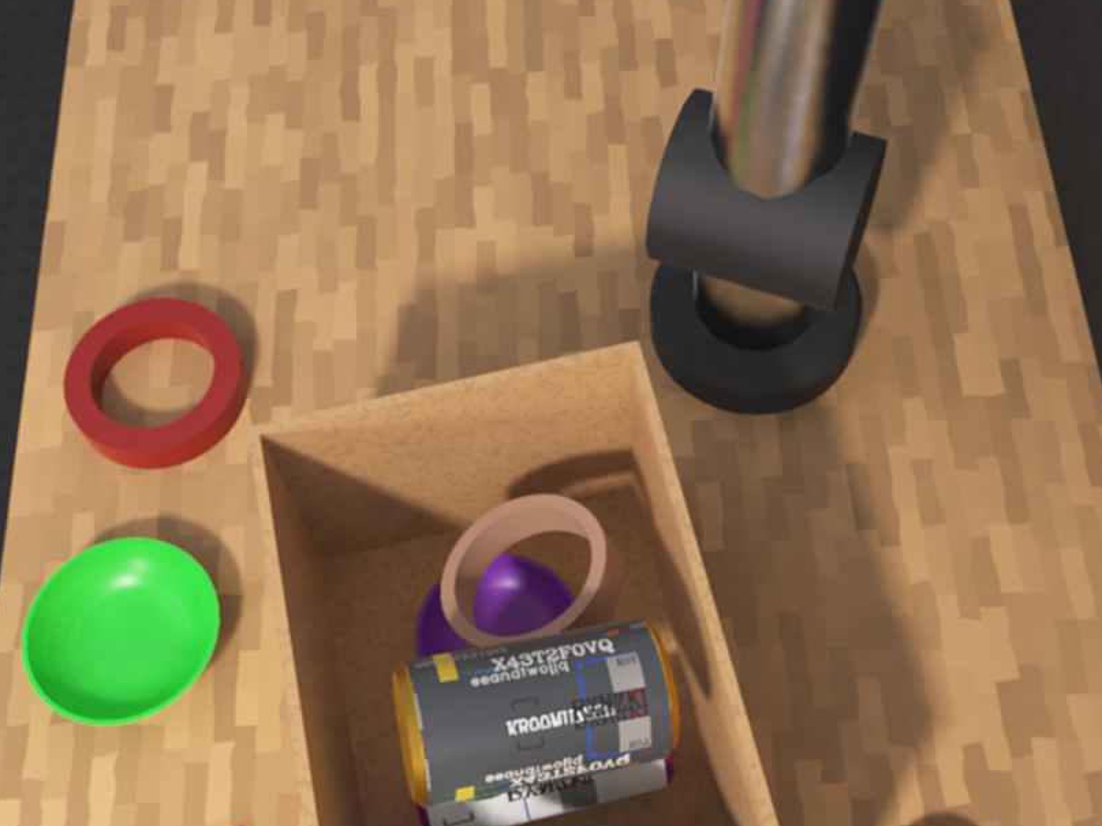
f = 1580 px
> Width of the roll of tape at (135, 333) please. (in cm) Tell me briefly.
10.7 centimetres wide.
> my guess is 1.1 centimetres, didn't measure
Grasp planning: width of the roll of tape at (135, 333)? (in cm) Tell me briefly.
Somewhere near 10.7 centimetres.
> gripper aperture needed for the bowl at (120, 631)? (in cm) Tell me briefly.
roughly 10.9 centimetres
